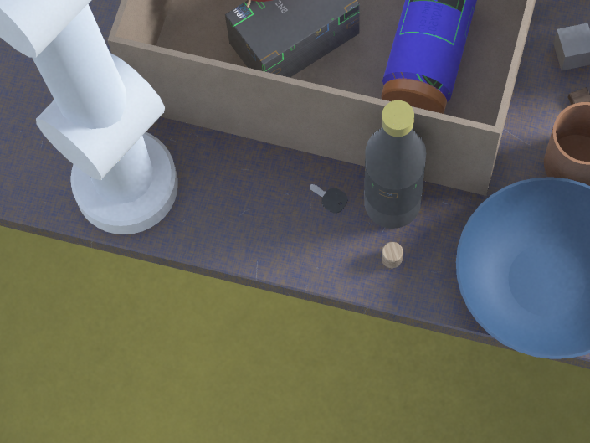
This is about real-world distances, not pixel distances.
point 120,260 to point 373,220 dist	0.95 m.
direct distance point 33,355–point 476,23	1.06 m.
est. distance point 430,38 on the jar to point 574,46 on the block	0.16 m.
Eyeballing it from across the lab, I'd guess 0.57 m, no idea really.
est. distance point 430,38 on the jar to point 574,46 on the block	0.16 m.
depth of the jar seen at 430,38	1.7 m.
